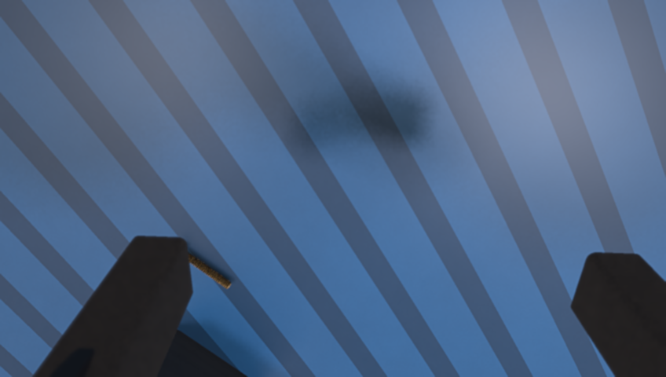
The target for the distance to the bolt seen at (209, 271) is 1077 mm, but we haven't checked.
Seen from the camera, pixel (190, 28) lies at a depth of 133 mm.
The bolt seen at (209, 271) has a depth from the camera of 162 mm.
